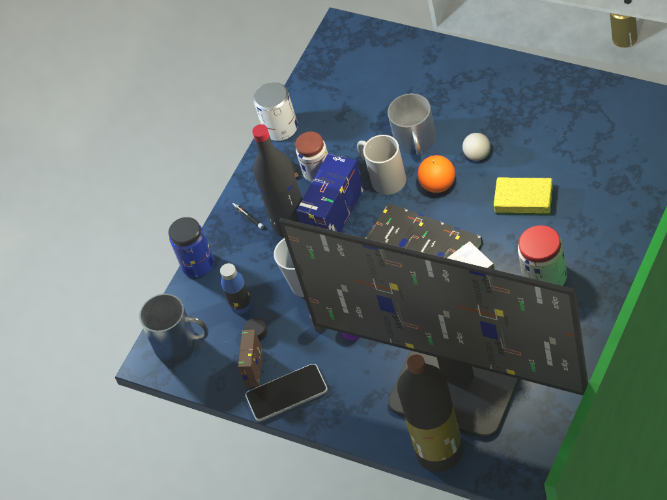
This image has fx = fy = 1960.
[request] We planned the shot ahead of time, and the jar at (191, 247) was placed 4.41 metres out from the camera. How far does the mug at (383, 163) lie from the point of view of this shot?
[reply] roughly 4.45 metres
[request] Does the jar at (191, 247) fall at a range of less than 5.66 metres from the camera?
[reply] yes
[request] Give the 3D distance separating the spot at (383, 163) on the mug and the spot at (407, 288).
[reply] roughly 0.59 metres
